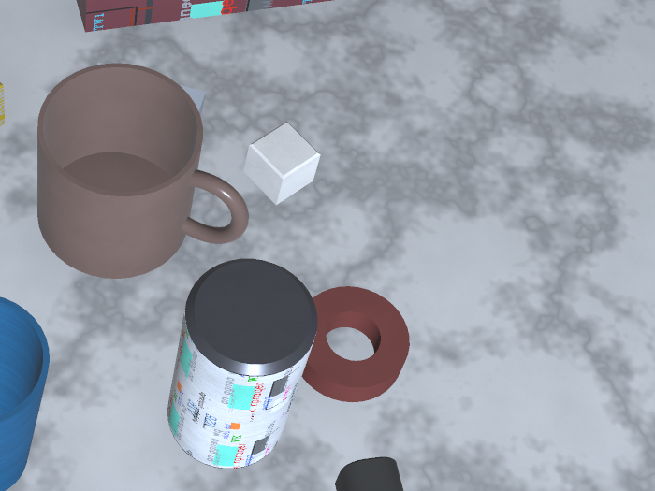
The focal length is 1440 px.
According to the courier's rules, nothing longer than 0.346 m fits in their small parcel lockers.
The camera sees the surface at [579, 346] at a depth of 0.875 m.
